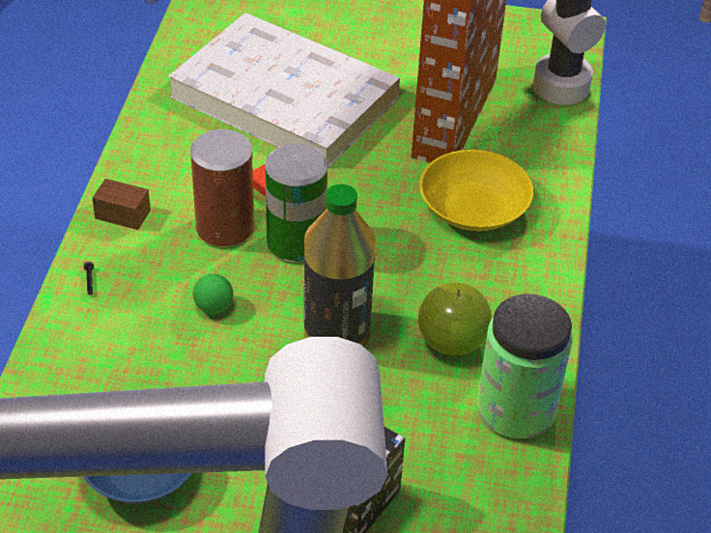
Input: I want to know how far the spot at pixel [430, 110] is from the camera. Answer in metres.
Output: 1.6
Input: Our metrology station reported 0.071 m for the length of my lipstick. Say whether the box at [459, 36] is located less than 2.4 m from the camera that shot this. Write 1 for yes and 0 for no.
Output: 1
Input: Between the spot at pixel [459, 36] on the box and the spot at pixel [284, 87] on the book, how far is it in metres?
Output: 0.3
